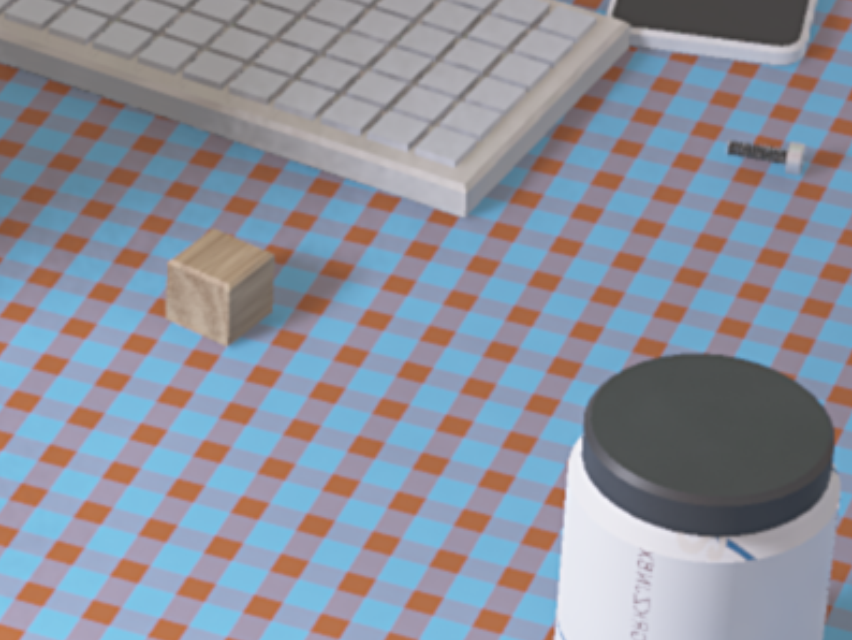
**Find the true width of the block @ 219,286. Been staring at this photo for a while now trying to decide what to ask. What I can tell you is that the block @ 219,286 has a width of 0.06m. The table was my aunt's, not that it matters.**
0.06m

